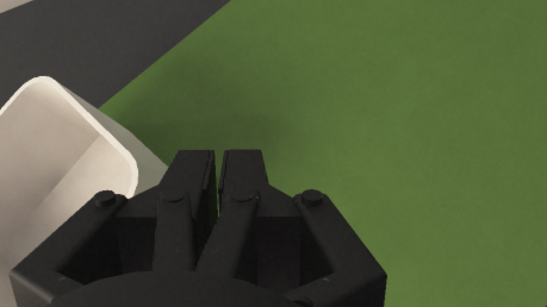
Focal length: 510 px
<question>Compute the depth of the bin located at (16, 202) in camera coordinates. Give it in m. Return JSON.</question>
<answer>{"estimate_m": 0.359}</answer>
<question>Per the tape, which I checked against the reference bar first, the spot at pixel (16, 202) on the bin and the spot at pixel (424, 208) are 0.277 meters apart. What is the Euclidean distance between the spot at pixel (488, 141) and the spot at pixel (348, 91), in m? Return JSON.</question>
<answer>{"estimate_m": 0.087}</answer>
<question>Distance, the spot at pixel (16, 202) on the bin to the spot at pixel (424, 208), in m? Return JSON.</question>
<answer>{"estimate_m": 0.277}</answer>
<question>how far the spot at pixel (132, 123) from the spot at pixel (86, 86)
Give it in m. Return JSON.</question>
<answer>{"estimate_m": 0.066}</answer>
